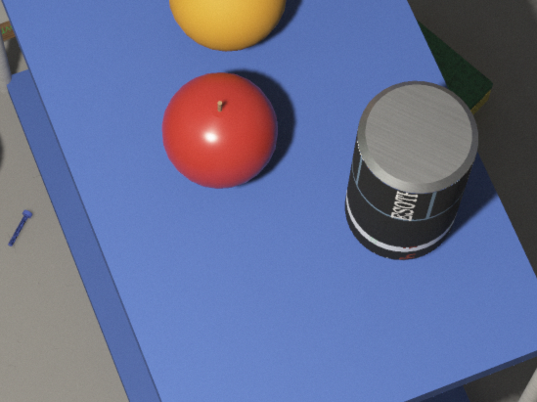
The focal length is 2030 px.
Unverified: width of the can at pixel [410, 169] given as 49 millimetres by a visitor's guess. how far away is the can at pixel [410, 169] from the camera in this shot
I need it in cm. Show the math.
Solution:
True span: about 6.3 cm
Edge pixels: (352, 159), (466, 182)
Apparent span = sqrt((466 - 352)^2 + (182 - 159)^2) = 116 px
Distance from the camera = focal length * true span / apparent span = 2030 * 6.3 / 116 = 110.2 cm
